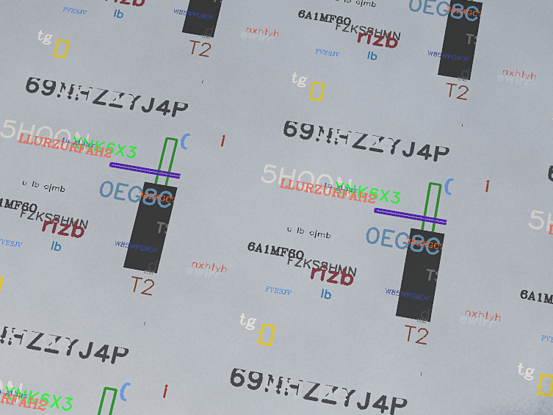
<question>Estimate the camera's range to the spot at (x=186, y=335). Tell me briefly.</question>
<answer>The depth is 51.4 cm.</answer>
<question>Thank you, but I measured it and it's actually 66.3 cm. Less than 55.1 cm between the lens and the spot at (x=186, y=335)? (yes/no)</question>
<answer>No.</answer>
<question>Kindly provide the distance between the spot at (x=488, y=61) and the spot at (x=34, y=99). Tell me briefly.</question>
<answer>18.7 cm</answer>
